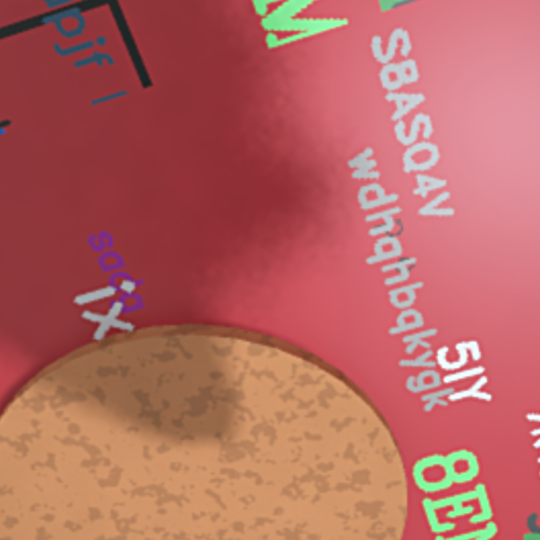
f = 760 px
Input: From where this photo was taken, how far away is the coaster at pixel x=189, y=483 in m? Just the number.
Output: 0.177
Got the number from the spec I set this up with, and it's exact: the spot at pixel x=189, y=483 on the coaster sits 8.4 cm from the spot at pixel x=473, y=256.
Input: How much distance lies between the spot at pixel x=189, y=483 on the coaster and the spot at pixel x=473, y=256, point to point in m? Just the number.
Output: 0.084
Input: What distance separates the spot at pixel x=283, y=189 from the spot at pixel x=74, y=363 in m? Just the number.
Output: 0.058
